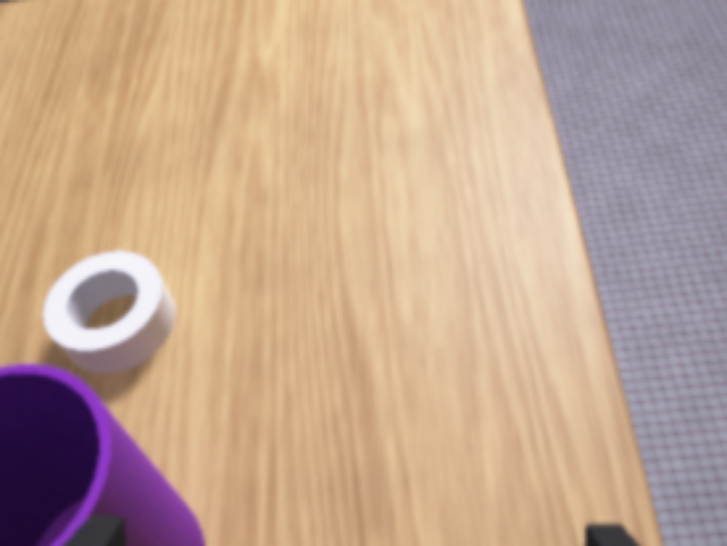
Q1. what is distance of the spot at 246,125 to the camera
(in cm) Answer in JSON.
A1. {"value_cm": 41.5}

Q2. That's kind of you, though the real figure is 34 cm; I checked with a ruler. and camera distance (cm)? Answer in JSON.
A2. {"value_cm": 34}

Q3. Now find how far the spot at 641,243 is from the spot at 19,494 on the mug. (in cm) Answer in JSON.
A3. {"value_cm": 103}

